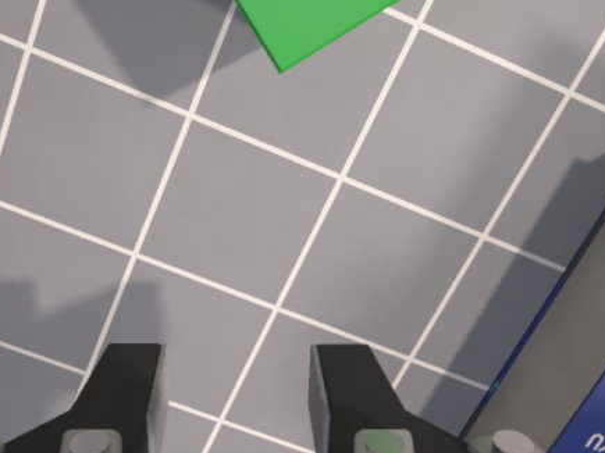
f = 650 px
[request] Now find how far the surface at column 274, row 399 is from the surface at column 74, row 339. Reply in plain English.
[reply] The 3D distance between the surface at column 74, row 339 and the surface at column 274, row 399 comes to 5.9 centimeters.
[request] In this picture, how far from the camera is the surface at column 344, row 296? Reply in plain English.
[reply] The surface at column 344, row 296 sits 17.9 centimeters from the camera.
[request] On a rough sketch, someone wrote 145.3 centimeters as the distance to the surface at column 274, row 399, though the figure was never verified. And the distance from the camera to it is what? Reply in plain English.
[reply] The surface at column 274, row 399 has a depth from the camera of 19 centimeters.
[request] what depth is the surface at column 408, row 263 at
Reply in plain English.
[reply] The camera is separated from the surface at column 408, row 263 by 17.6 centimeters.
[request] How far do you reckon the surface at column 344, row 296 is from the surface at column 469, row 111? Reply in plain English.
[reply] Going straight from the surface at column 344, row 296 to the surface at column 469, row 111 covers 5.8 centimeters.
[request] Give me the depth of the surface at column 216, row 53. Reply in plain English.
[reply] The camera depth at the surface at column 216, row 53 is 15.1 centimeters.
